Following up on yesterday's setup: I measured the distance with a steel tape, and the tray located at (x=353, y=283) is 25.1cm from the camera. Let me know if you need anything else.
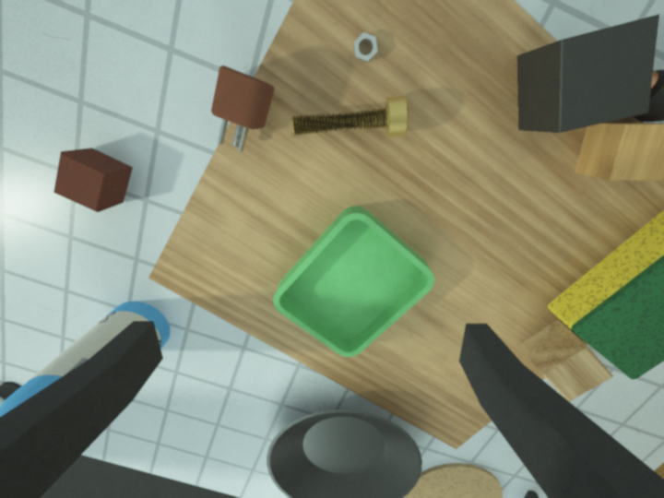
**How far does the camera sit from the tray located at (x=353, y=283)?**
25.1cm

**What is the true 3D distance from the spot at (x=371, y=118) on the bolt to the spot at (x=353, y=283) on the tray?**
12cm

